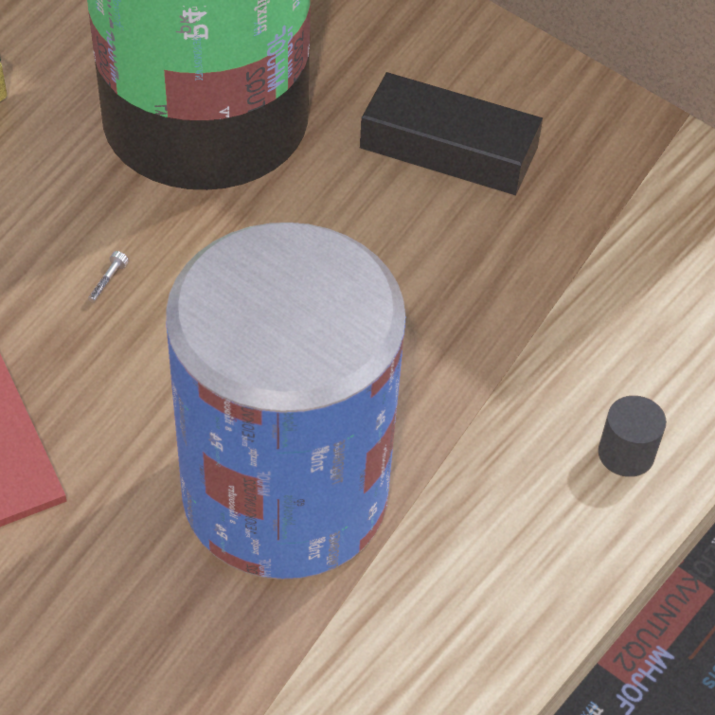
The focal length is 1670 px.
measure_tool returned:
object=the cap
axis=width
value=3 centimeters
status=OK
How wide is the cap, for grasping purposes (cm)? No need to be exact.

3 centimeters

